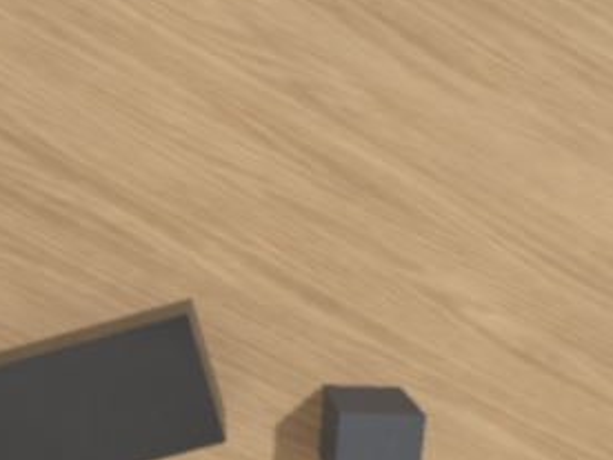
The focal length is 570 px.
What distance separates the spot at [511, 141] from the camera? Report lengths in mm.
Looks like 279 millimetres.
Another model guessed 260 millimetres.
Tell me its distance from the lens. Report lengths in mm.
Maybe 279 millimetres.
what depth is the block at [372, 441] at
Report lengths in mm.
Roughly 239 millimetres from the viewpoint.
